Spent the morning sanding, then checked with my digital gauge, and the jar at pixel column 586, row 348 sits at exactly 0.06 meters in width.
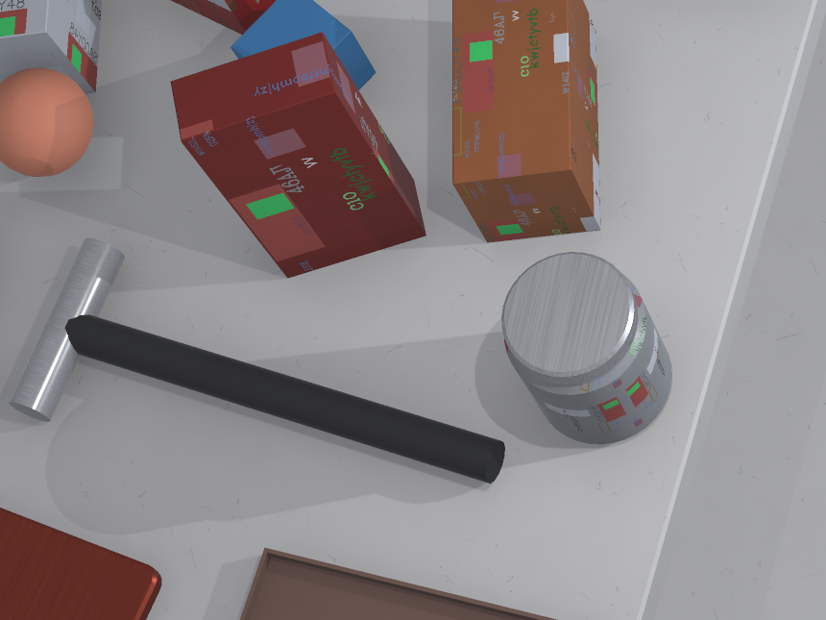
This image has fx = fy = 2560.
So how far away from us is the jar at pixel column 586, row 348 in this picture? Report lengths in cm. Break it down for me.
Physical span = 6.0 cm (as stated)
Endpoints: (523, 379), (649, 316)
Apparent span = √((649 - 523)² + (379 - 316)²) = 141 px
Distance from the camera = focal length × physical span / apparent span = 2560 × 6.0 / 141 = 108.9 cm
